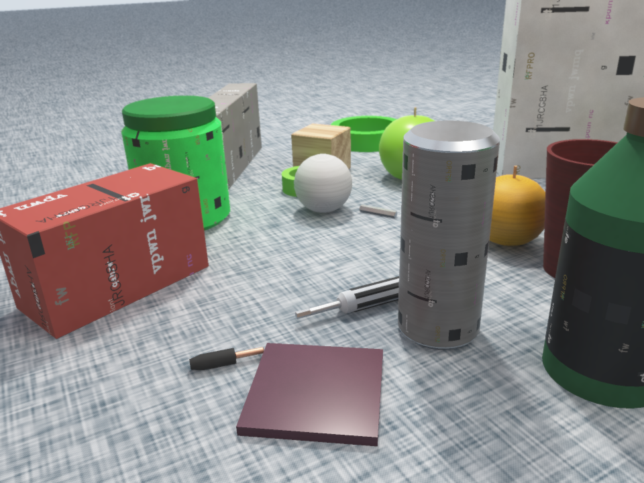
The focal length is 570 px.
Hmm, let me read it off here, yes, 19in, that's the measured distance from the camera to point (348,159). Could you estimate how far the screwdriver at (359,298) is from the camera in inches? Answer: 11.1in
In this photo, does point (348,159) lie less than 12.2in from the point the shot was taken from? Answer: No
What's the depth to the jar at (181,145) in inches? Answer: 13.8in
